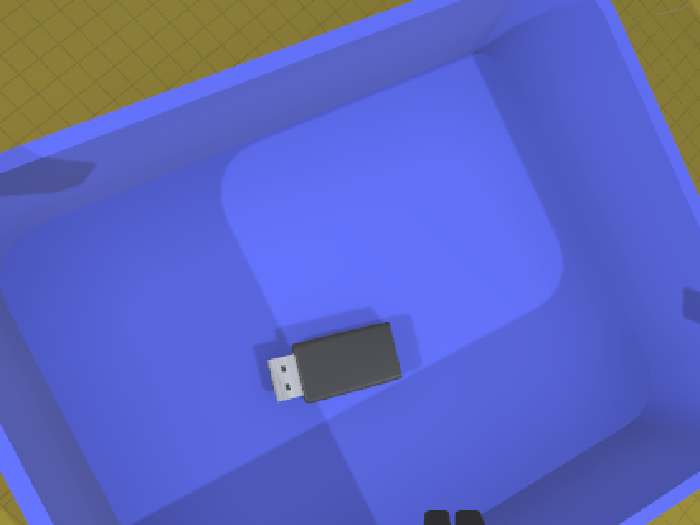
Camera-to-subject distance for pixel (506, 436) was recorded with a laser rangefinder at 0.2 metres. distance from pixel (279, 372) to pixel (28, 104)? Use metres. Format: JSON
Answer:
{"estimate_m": 0.095}
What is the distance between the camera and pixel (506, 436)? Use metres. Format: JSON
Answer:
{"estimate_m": 0.2}
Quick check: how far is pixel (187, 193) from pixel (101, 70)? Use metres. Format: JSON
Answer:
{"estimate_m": 0.04}
